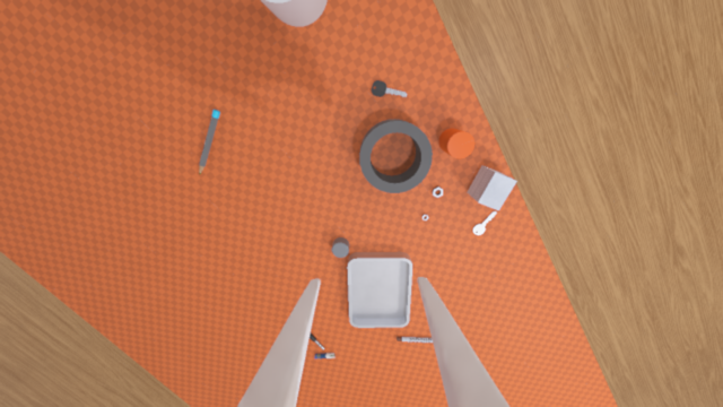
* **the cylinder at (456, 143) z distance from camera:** 39.4 cm
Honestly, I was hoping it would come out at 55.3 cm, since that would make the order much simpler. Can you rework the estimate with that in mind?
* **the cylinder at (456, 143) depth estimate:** 39.4 cm
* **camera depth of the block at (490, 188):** 41.9 cm
